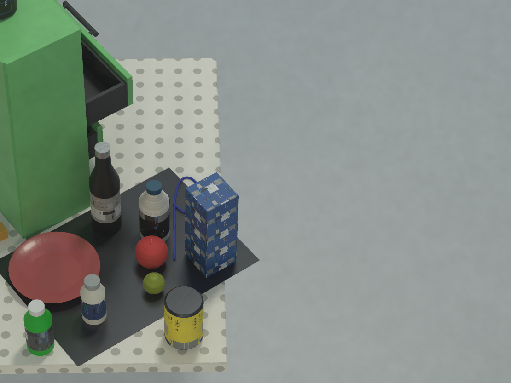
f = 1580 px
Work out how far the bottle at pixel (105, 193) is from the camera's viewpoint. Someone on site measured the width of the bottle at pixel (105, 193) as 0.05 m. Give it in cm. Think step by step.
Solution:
Physical size ≈ 5.0 cm (your figure)
Endpoints: (89, 189), (119, 188)
Size in pixels = sqrt((119 - 89)^2 + (189 - 188)^2) = 30 px
Distance from the camera = focal length * physical size / size in pixels = 1580 * 5.0 / 30 = 263.3 cm
